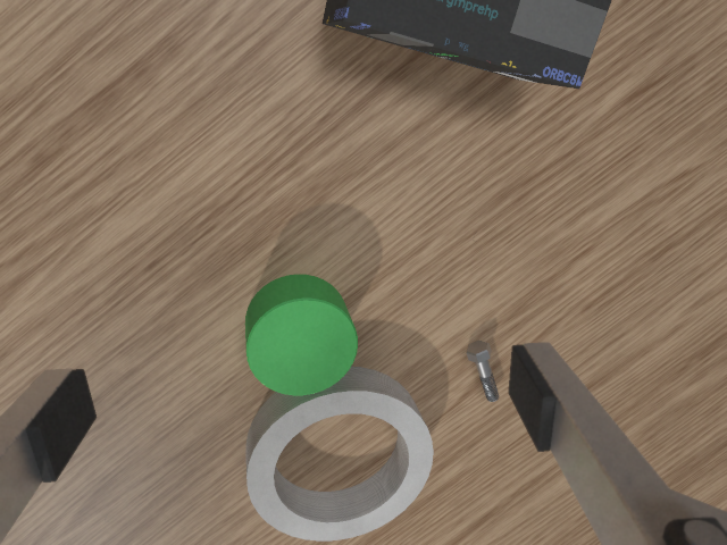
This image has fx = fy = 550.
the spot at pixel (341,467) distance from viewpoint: 0.334 metres
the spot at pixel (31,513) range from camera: 0.3 metres
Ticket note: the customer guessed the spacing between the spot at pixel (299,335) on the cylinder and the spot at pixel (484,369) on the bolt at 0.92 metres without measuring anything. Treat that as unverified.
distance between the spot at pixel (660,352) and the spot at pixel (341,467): 0.216 metres
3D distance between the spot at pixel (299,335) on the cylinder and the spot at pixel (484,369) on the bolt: 0.118 metres
